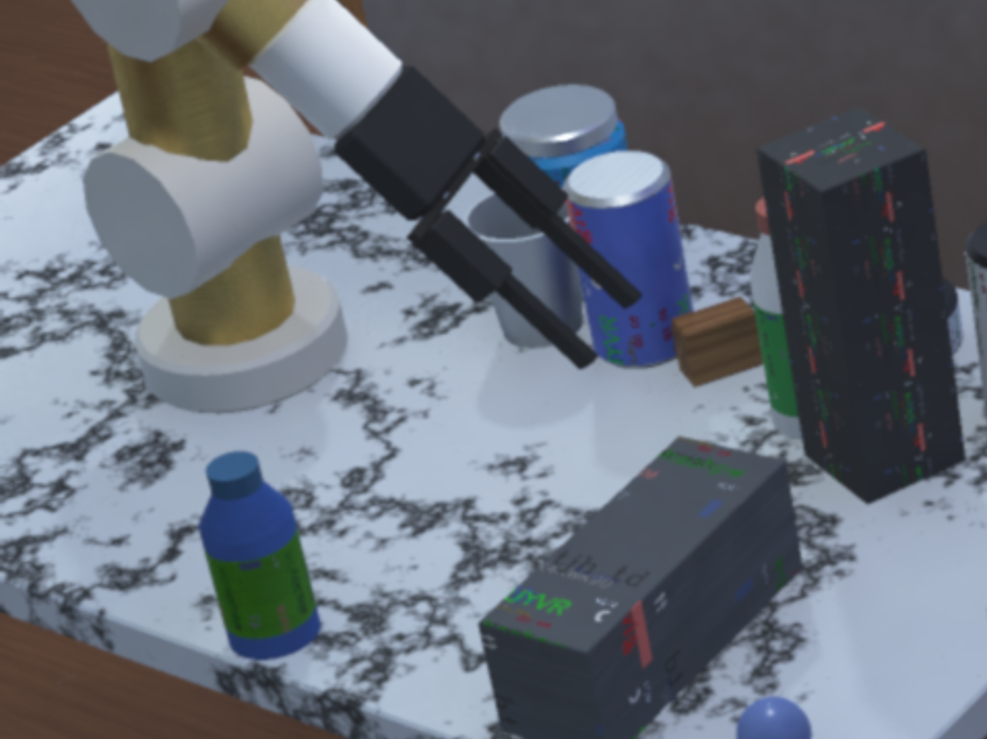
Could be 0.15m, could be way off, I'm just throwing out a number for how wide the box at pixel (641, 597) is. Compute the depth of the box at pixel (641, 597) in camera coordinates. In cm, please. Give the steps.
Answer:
Actual size ~ 10.0 cm
Edges: (579, 531), (709, 661)
Apparent size = sqrt((709 - 579)**2 + (661 - 531)**2) = 184 px
Focal length ~ 3720 px
Depth = focal length * actual size / apparent size = 3720 * 10.0 / 184 = 202.2 cm
